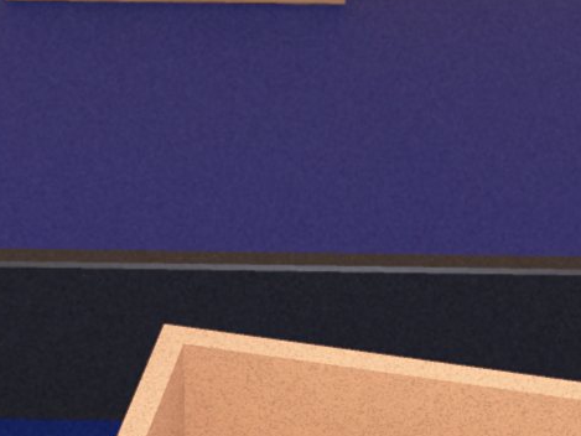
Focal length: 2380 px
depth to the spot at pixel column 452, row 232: 2.823 m
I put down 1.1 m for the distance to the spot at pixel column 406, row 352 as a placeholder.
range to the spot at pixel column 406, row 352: 2.472 m
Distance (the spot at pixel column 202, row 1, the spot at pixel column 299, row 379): 2.164 m
